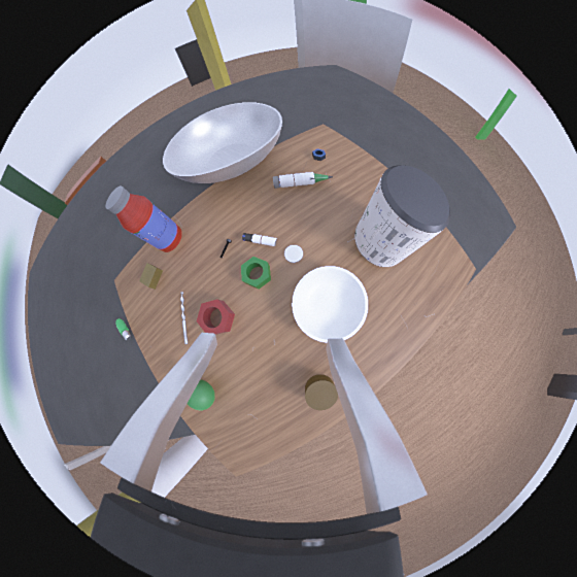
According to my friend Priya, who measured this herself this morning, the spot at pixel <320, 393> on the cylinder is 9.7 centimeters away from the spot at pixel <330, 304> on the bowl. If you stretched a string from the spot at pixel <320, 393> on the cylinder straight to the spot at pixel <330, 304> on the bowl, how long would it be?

9.7 centimeters

